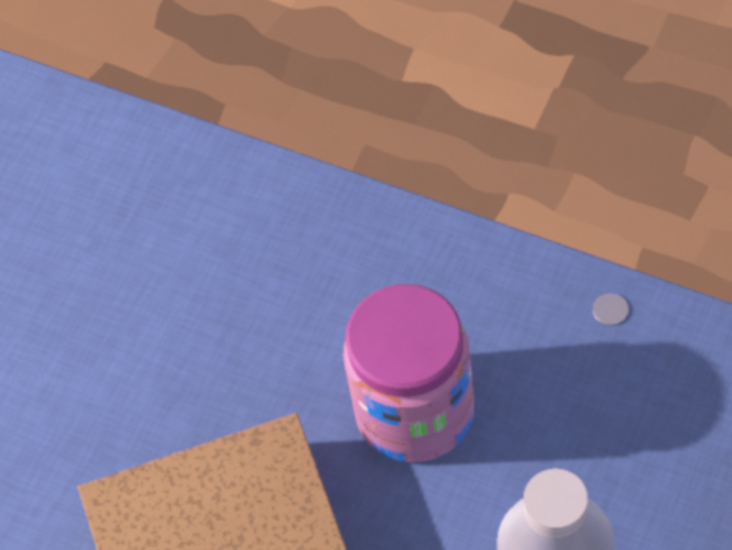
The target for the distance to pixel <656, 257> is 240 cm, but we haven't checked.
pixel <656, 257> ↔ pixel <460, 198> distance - 19.8 cm
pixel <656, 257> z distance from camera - 205.7 cm
